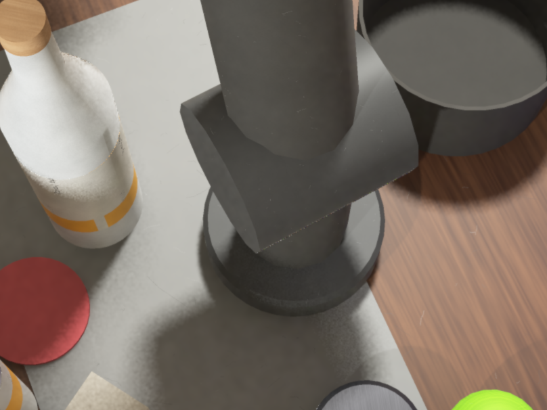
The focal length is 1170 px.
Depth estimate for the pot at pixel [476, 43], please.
It's 990 millimeters away.
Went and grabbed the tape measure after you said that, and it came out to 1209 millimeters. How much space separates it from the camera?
1209 millimeters.
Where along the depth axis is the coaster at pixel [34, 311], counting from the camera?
It's 1108 millimeters away.
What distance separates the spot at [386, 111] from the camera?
873 millimeters.
